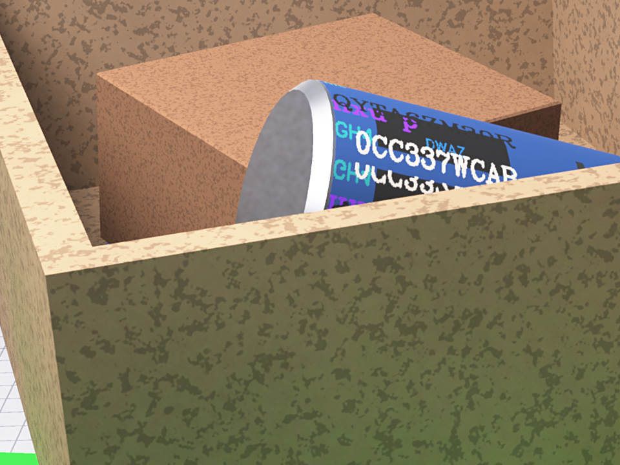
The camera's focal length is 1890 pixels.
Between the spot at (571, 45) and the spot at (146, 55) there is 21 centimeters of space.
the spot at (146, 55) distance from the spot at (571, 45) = 21 centimeters
